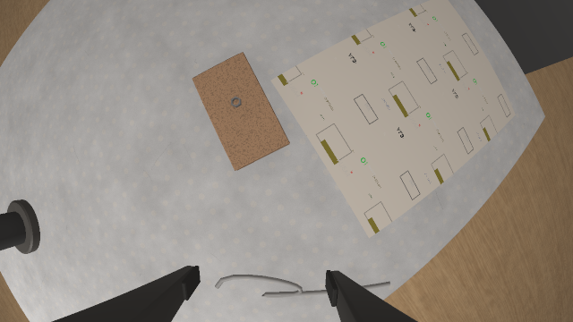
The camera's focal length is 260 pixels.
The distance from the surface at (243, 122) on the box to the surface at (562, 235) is 83.3 in.
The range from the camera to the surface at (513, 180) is 39.5 in.
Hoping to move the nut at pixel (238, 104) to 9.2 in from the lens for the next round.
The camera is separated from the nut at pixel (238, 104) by 10 in.
